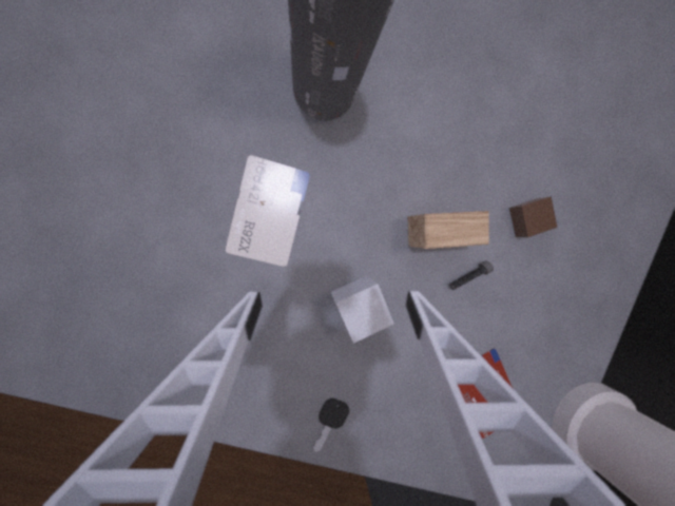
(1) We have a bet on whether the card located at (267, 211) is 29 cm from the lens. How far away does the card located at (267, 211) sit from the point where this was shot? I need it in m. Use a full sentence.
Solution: The distance from the camera to the card located at (267, 211) is 0.229 m.
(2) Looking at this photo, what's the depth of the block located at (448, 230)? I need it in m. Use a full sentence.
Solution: Along the camera's viewing axis, the block located at (448, 230) is 0.215 m out.
